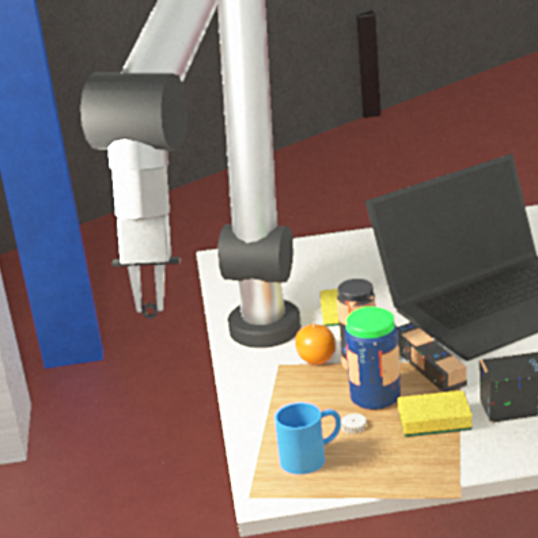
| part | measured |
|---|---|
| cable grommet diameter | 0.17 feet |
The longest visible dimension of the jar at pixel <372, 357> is 0.5 feet.
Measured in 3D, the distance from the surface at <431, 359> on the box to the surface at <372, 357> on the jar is 0.5 feet.
